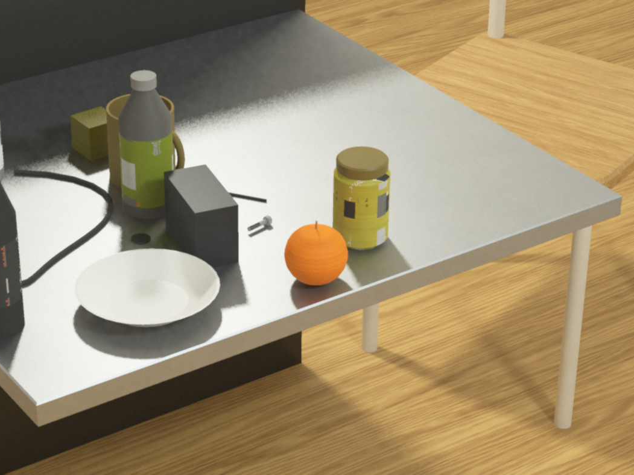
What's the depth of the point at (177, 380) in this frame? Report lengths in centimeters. 288
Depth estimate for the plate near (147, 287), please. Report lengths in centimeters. 198
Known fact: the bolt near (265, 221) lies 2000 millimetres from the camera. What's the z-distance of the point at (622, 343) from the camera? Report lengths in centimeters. 294
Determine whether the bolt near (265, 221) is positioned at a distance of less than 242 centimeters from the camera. Yes
